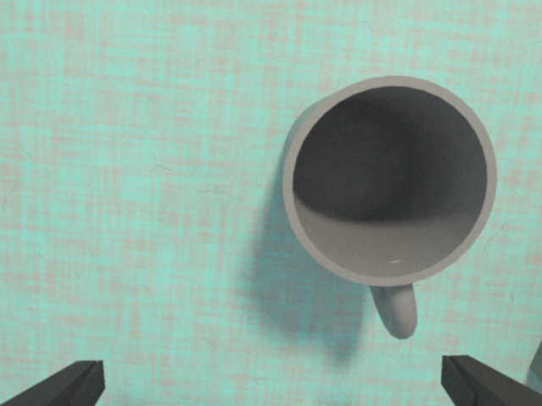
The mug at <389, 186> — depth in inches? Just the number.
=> 9
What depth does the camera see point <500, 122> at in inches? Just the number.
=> 8.8
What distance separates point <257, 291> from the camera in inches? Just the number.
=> 9.6
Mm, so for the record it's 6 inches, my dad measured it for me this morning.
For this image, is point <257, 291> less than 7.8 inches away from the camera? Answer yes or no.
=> yes
